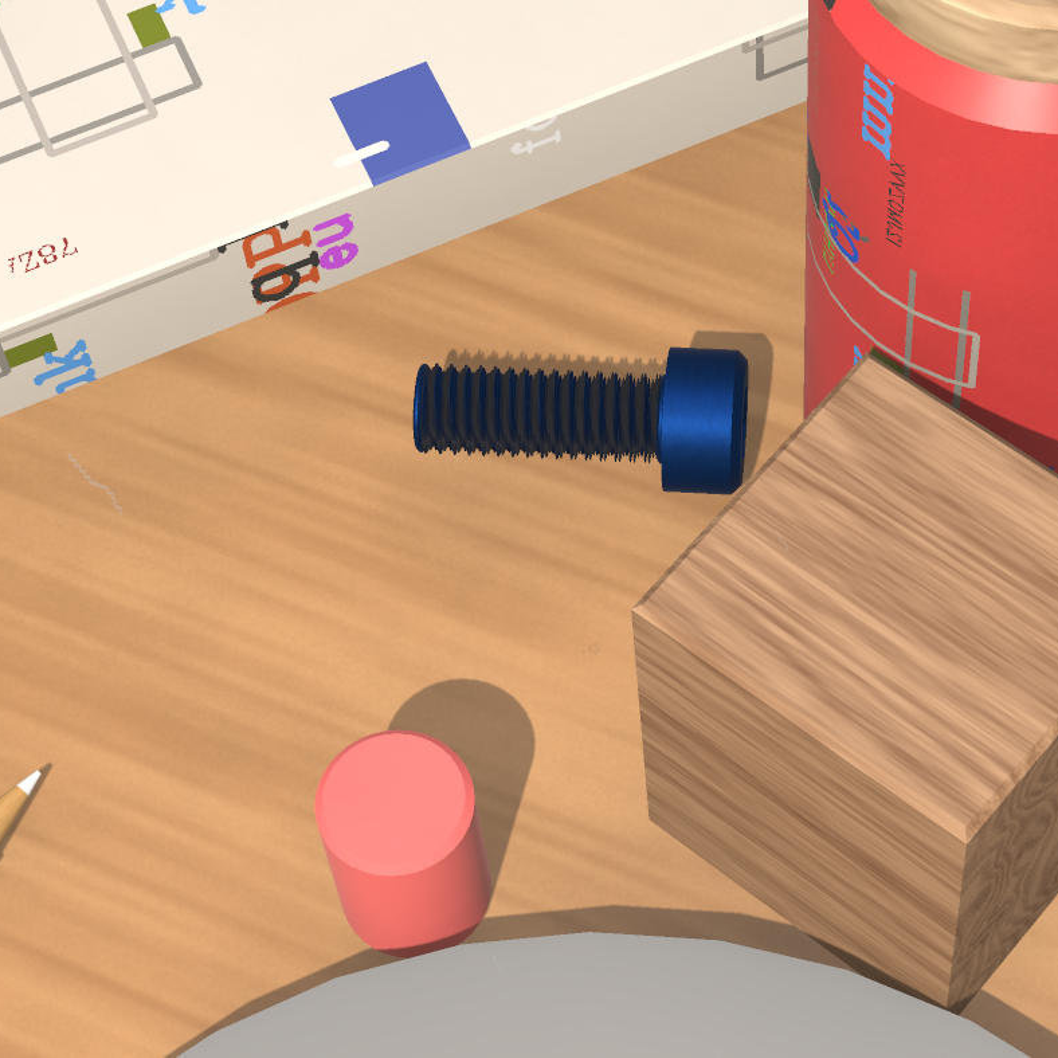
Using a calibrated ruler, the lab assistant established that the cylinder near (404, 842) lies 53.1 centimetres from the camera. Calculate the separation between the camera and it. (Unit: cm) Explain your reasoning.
Depth = 53.1 cm (your figure)
There's nothing to calculate: the depth is 53.1 cm.
